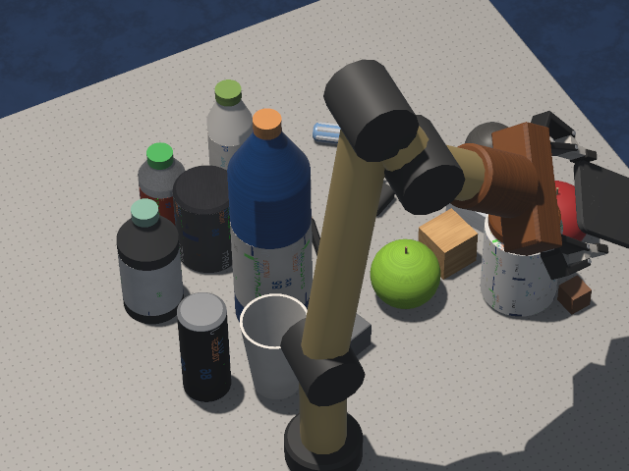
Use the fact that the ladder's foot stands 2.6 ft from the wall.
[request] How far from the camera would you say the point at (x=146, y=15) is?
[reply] 12.6 ft
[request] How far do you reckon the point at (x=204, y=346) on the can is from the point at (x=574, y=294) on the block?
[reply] 1.4 ft
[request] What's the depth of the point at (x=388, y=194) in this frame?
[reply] 8.9 ft
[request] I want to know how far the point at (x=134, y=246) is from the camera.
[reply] 8.3 ft
